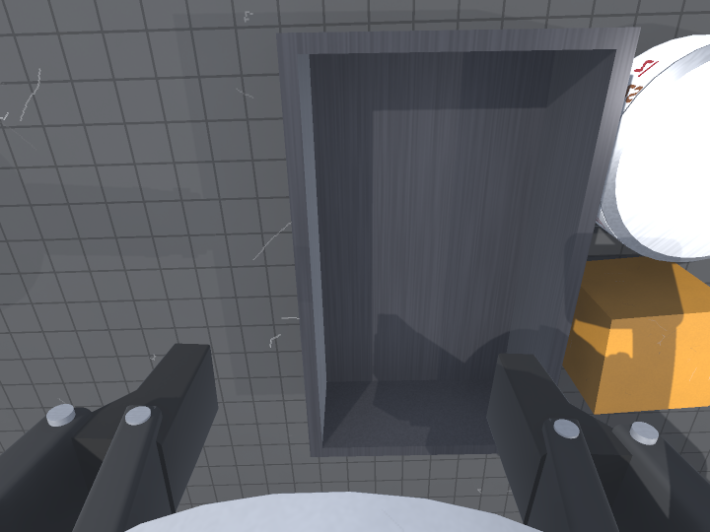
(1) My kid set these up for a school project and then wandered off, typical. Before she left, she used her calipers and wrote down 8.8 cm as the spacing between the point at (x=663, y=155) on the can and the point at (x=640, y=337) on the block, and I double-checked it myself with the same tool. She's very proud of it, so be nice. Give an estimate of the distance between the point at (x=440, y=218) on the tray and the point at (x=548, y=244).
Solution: 5.9 cm
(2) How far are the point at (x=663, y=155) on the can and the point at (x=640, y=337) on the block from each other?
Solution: 8.8 cm
